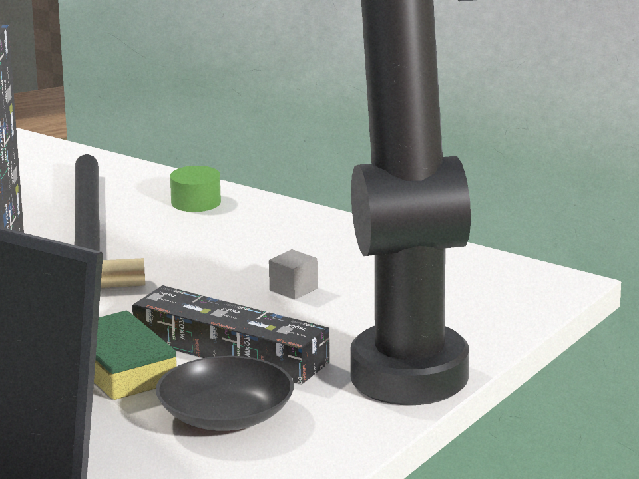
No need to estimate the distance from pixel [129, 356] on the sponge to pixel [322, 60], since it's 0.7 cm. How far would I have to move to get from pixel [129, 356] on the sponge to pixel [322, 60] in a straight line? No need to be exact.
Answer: 0.7 cm can't be right. It looks like about 0.7 m.
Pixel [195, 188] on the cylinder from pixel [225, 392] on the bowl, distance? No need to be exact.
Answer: around 0.4 m
